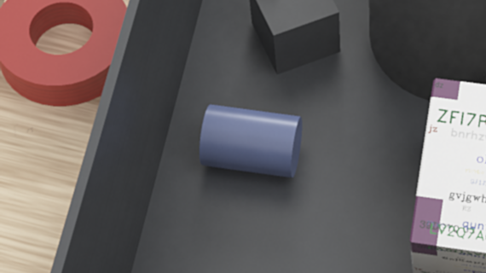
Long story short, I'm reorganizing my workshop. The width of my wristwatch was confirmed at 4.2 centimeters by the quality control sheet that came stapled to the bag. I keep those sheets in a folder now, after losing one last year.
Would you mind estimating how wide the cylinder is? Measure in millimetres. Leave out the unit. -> 28
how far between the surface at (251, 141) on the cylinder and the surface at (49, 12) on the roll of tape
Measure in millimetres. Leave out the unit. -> 138
